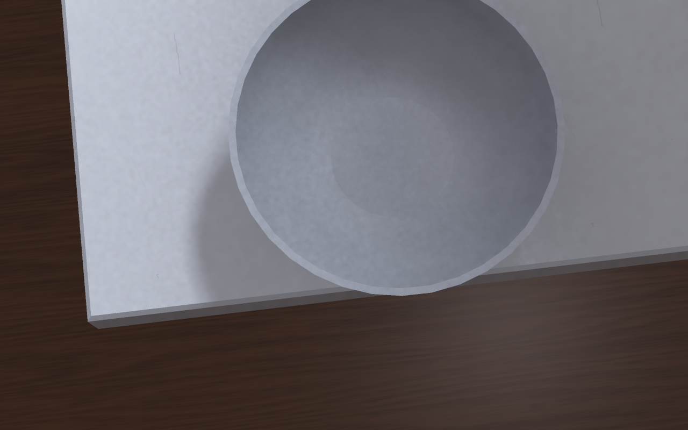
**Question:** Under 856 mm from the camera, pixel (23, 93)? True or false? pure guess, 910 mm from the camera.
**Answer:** False

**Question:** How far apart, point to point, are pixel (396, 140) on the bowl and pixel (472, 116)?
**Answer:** 35 mm

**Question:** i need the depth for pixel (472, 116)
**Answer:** 591 mm

